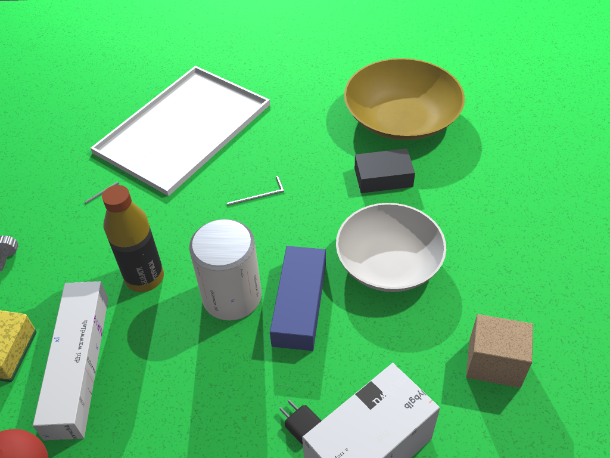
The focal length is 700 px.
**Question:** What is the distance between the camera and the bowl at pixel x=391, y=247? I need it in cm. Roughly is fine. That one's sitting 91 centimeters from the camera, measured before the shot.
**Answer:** 91 centimeters

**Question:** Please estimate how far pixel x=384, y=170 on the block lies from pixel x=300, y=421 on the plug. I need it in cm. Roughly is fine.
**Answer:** approx. 38 centimeters

